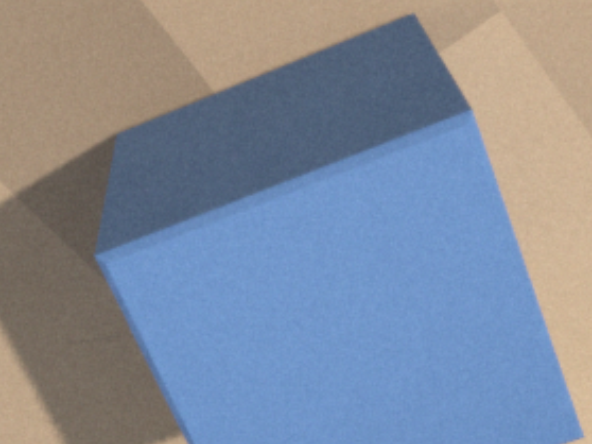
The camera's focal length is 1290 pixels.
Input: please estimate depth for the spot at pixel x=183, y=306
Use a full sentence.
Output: Along the camera's viewing axis, the spot at pixel x=183, y=306 is 12 cm out.
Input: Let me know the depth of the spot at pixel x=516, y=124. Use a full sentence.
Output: The z-distance from the camera to the spot at pixel x=516, y=124 is 15 cm.
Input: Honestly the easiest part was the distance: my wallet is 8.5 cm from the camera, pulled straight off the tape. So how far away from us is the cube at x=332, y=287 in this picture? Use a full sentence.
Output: In camera coordinates, the cube at x=332, y=287 has a depth of 12 cm.
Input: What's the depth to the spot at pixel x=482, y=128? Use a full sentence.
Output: The distance from the camera to the spot at pixel x=482, y=128 is 15 cm.
